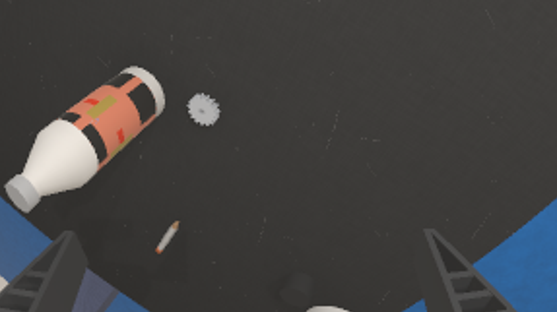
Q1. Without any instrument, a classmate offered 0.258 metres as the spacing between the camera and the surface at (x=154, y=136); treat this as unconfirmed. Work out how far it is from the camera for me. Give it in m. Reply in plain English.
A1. The depth of the surface at (x=154, y=136) is 0.464 metres.

